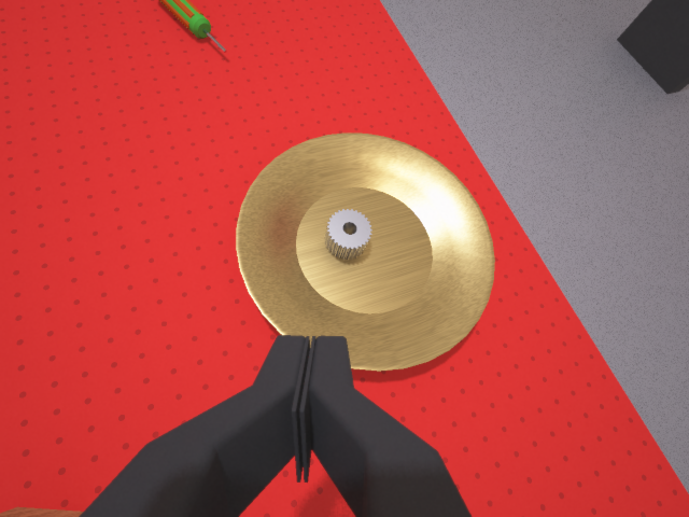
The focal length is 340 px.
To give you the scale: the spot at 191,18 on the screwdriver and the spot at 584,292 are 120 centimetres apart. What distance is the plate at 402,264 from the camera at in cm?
25.4

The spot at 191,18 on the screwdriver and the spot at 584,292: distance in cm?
120

